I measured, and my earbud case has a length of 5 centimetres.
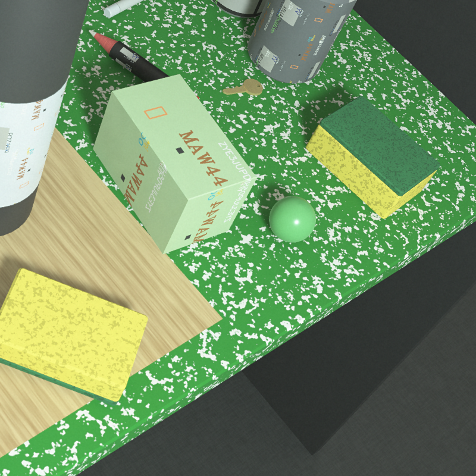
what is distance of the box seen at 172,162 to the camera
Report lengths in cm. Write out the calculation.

Real span ≈ 14.6 cm
Edge pixels: (124, 88), (221, 233)
Span in pixels = sqrt((221 - 124)^2 + (233 - 88)^2) = 174 px
Focal length ≈ 990 px
Depth = focal length * real span / span in pixels = 990 * 14.6 / 174 = 83.1 cm
